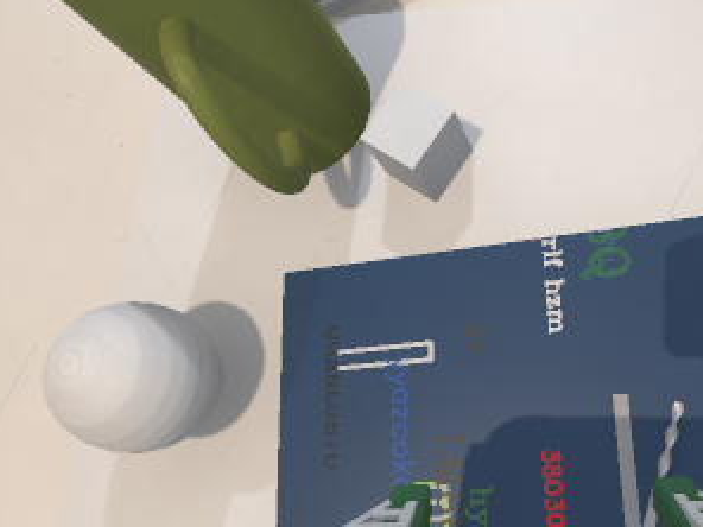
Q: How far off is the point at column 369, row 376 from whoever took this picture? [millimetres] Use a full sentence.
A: Along the camera's viewing axis, the point at column 369, row 376 is 203 mm out.
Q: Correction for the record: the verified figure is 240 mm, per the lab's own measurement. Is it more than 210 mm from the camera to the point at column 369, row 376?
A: Yes.
